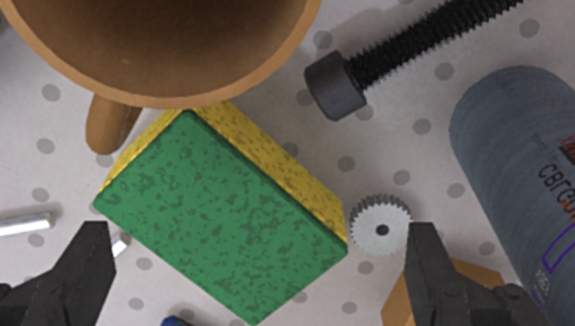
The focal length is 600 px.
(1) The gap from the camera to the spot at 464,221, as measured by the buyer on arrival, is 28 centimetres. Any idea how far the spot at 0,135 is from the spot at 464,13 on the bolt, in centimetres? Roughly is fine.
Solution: 20 centimetres
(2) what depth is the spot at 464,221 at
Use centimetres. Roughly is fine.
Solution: 28 centimetres
